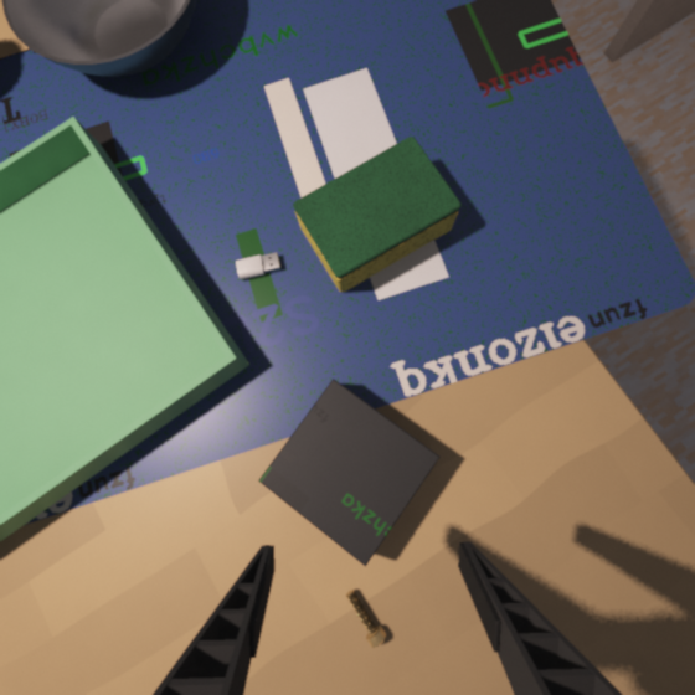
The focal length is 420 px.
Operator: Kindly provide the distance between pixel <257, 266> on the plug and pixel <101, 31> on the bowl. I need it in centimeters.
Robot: The direct distance between pixel <257, 266> on the plug and pixel <101, 31> on the bowl works out to 25.5 centimeters.
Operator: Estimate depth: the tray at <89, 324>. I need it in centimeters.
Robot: Along the camera's viewing axis, the tray at <89, 324> is 30.9 centimeters out.
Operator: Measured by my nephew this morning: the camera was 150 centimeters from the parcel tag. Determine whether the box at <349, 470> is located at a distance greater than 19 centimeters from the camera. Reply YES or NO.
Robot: YES
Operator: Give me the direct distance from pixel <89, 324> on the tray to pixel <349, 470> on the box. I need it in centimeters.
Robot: From pixel <89, 324> on the tray to pixel <349, 470> on the box it is 21.8 centimeters.
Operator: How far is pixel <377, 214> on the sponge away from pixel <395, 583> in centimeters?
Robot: Between pixel <377, 214> on the sponge and pixel <395, 583>, the distance is 23.9 centimeters.
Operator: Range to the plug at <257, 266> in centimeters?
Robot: Along the camera's viewing axis, the plug at <257, 266> is 30.4 centimeters out.
